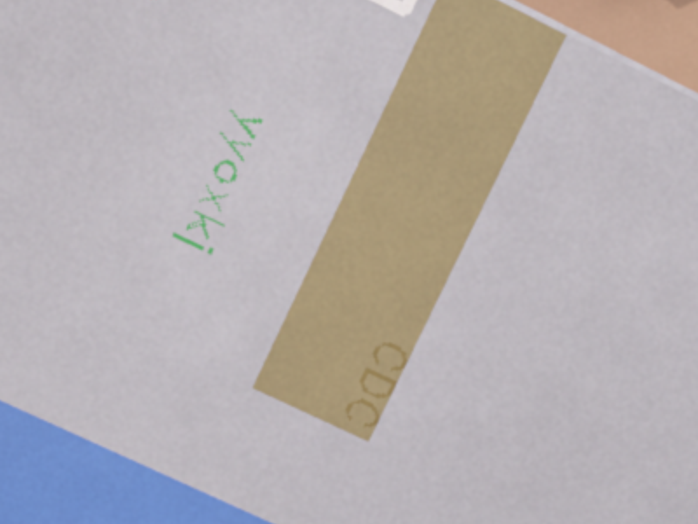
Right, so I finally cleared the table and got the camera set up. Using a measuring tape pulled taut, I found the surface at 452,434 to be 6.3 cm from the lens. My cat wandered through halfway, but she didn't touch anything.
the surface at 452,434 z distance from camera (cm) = 6.3
